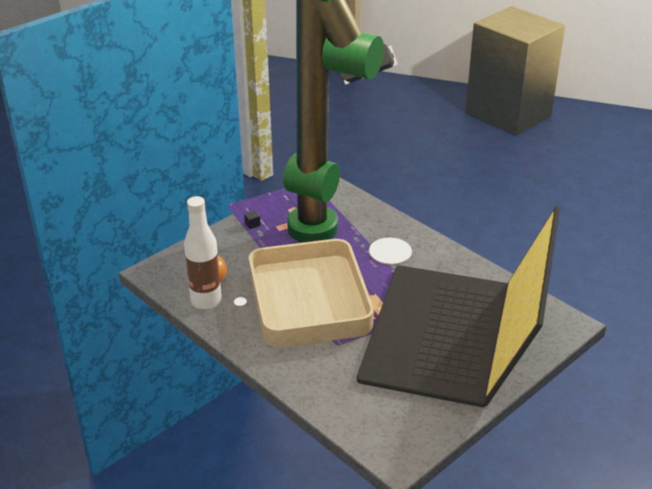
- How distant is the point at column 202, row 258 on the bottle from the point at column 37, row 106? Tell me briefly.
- About 0.55 meters, straight-line.
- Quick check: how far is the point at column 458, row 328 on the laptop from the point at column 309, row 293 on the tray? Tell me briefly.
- Looks like 0.3 meters.
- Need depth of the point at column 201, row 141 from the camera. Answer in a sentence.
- I'd say 2.39 meters.
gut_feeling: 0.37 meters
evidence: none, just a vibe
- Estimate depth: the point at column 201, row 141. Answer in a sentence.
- It's about 2.39 meters away.
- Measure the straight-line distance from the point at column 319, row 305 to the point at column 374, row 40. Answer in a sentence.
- It comes to 0.51 meters.
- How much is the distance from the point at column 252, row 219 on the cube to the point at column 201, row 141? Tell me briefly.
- Just about 0.43 meters.
